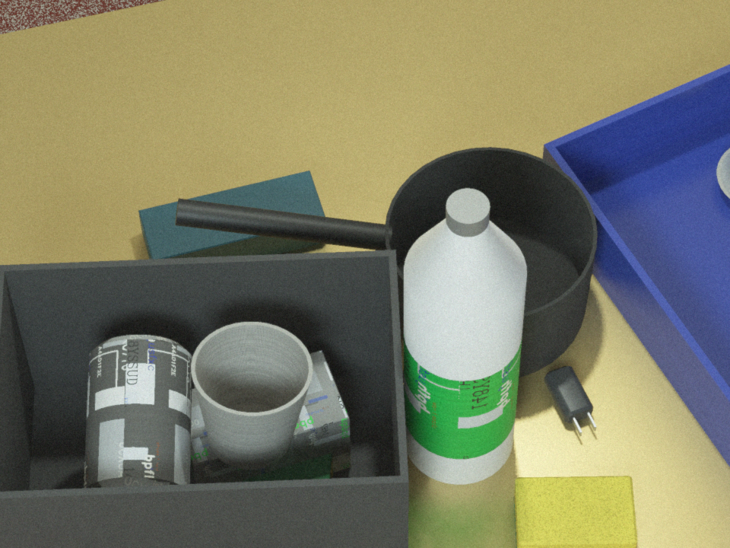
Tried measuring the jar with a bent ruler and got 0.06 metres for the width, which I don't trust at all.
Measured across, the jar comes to 0.08 metres.
